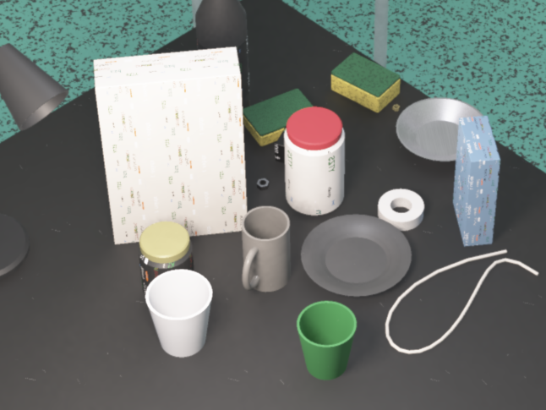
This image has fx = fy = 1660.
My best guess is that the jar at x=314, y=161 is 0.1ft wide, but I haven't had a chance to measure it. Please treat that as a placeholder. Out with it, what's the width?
0.3ft

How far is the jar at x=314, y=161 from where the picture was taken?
7.7ft

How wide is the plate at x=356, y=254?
0.5ft

